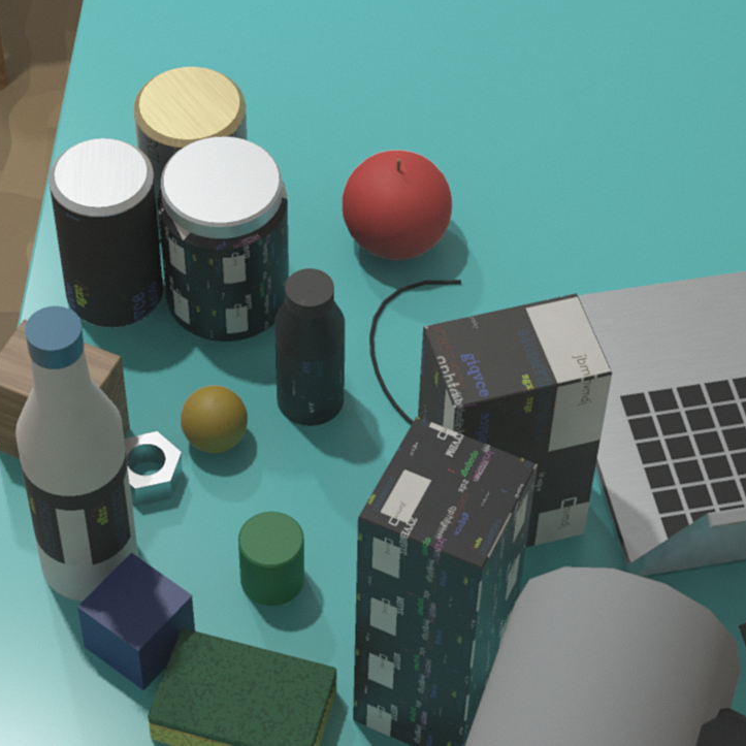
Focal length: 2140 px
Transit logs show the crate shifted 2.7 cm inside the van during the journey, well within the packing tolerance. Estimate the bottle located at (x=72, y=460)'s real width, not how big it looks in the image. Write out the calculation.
Distance ≈ 120.1 cm
Endpoints: (21, 459), (124, 444)
Size in pixels = √((124 − 21)² + (459 − 444)²) = 104 px
True size = distance × size in pixels / focal length = 120.1 × 104 / 2140 = 5.8 cm
